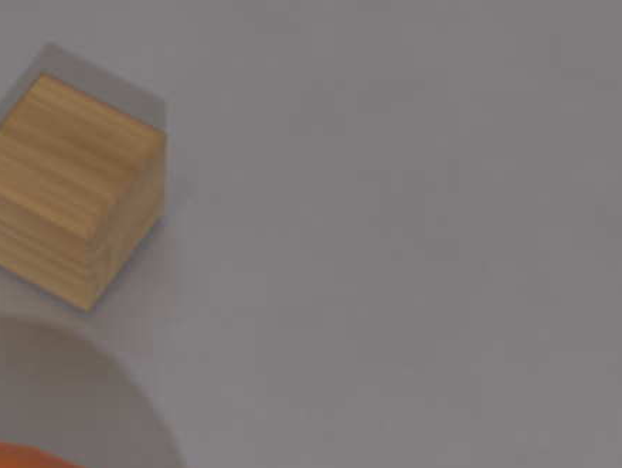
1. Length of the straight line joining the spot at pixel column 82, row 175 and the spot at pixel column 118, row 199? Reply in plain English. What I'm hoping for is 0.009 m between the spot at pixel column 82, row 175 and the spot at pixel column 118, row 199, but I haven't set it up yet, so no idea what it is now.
That's roughly 0.007 m.
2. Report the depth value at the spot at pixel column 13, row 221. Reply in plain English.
I'd say 0.398 m.
